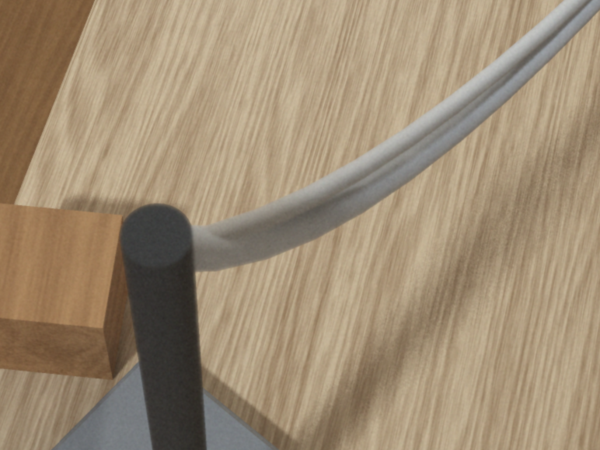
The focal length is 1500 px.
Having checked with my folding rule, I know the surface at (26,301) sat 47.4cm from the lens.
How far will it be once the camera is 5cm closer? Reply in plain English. Going by the figure you gave, it's 42.4cm.
